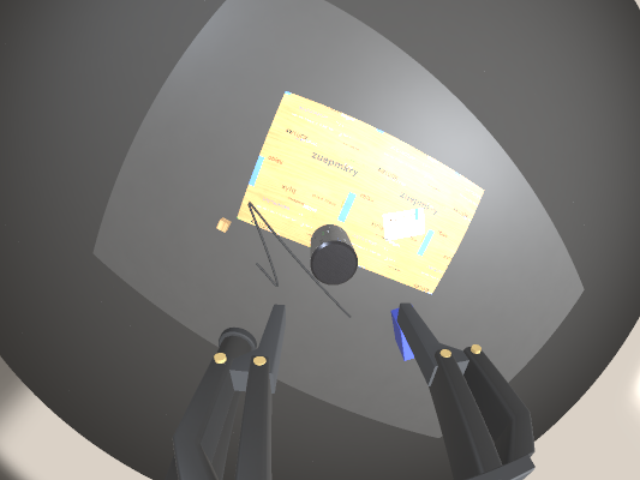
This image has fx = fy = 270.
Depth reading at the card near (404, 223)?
50.1 centimetres
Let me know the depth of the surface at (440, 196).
48.7 centimetres
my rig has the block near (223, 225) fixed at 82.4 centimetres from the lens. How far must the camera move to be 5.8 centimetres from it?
76.6 centimetres
